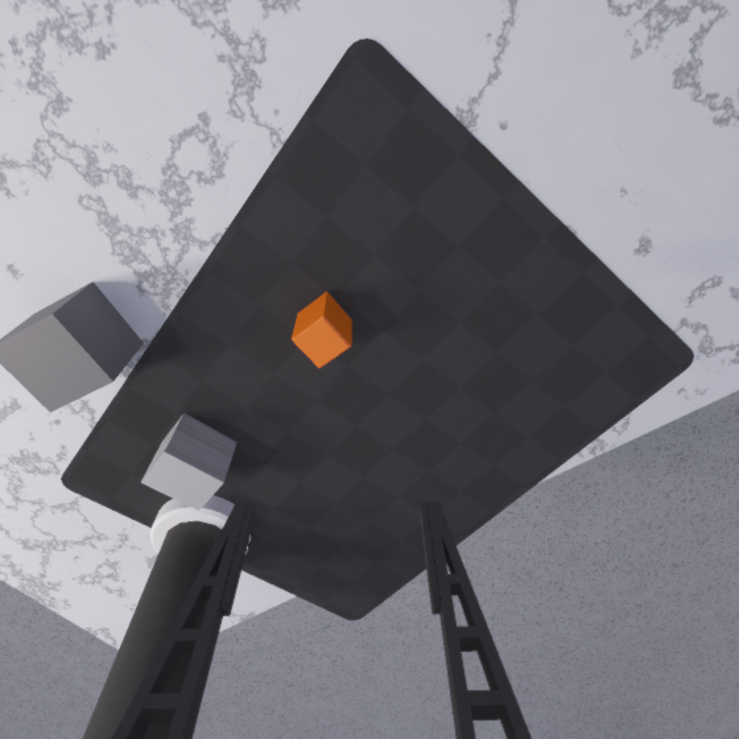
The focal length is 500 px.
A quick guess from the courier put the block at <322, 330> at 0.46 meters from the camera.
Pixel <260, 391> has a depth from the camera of 0.41 meters.
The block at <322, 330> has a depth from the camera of 0.33 meters.
